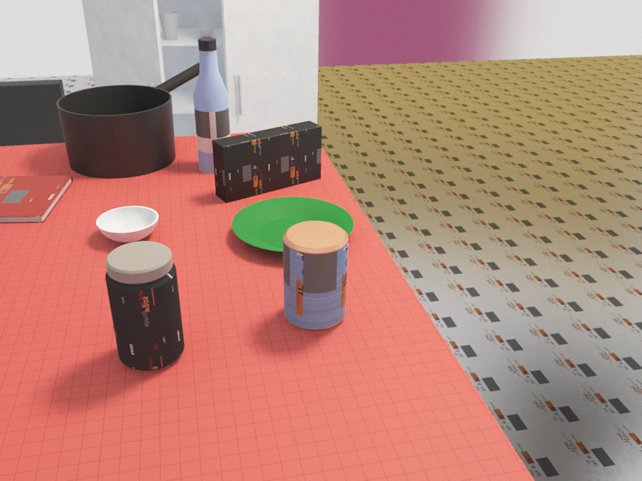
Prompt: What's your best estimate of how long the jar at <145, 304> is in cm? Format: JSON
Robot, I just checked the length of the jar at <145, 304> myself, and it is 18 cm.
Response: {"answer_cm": 18}

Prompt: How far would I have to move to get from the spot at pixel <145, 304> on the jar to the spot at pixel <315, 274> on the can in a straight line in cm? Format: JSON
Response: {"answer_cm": 25}

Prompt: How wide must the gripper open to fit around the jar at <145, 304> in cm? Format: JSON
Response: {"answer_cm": 9}

